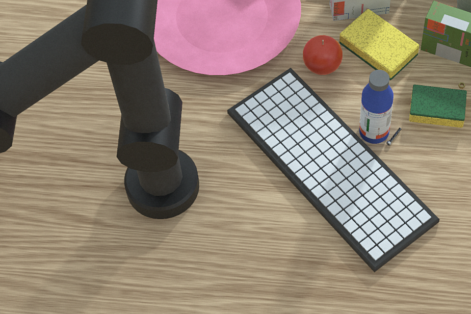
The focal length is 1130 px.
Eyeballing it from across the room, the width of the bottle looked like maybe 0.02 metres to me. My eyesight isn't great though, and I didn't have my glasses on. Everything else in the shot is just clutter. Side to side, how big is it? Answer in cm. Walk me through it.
Depth ≈ 170.2 cm
Edge pixels: (361, 105), (392, 108)
Apparent span = √((392 - 361)² + (108 - 105)²) = 31 px
True span = depth × apparent span / focal length = 170.2 × 31 / 1130 = 4.7 cm
